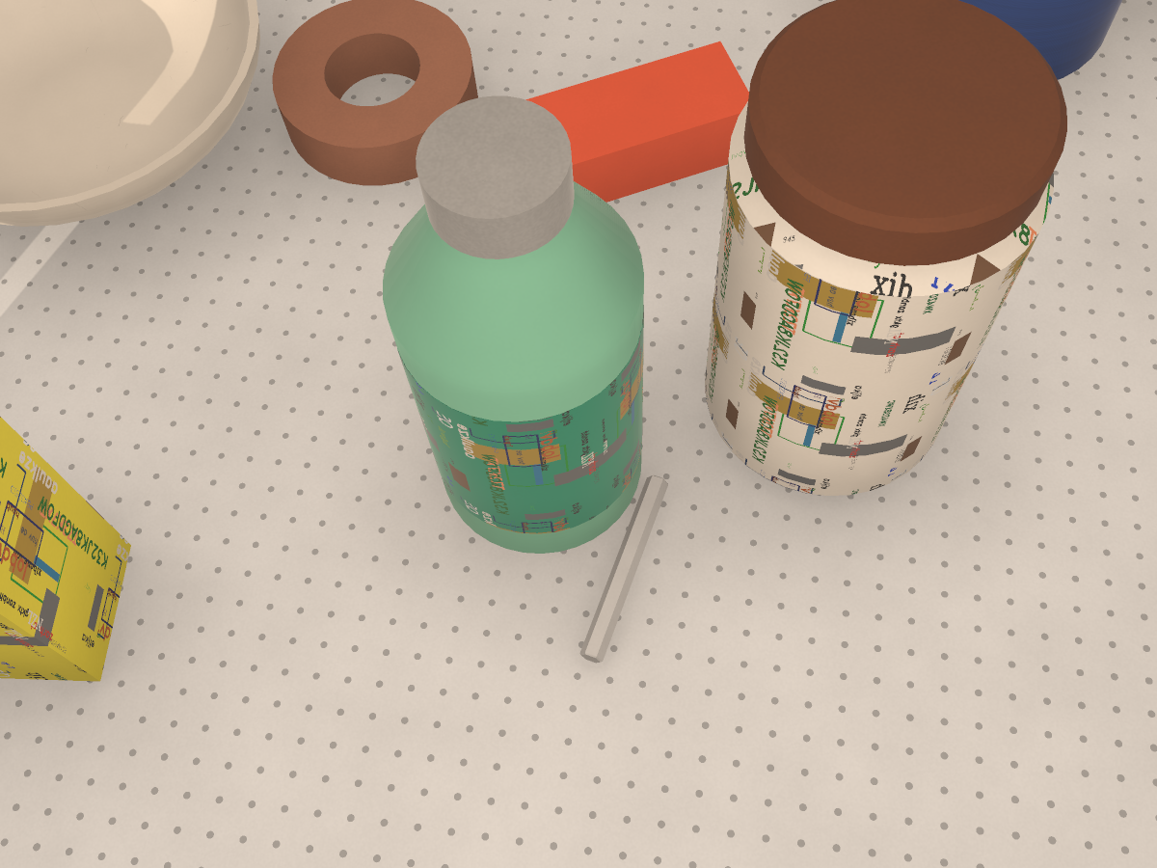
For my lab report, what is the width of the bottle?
56 millimeters
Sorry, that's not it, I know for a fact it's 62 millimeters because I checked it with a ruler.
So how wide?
62 millimeters
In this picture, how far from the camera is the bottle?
275 millimeters
